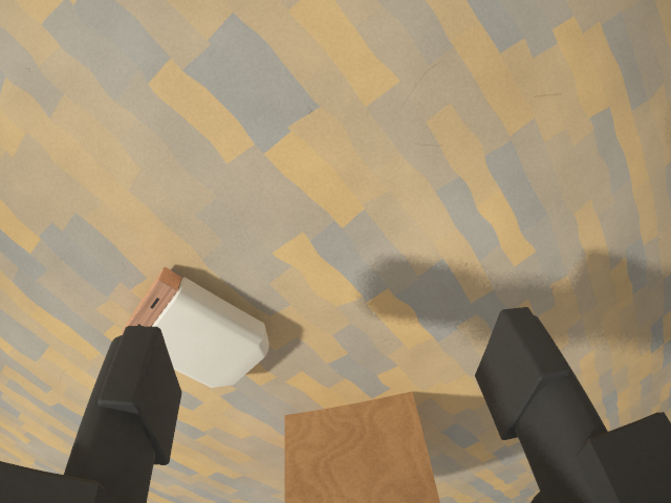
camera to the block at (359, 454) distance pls 15 centimeters
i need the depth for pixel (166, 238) 11.9 centimeters
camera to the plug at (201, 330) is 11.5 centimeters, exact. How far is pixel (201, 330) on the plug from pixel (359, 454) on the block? 7.6 centimeters
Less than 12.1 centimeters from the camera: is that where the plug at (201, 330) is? yes
